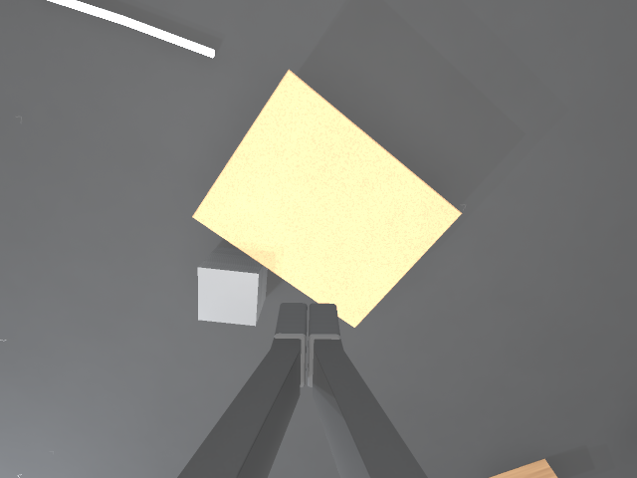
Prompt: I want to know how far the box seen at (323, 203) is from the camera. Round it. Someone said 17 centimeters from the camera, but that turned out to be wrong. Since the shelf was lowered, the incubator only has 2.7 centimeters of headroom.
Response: Roughly 22 centimeters.

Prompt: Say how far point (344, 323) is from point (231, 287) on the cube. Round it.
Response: Roughly 11 centimeters.

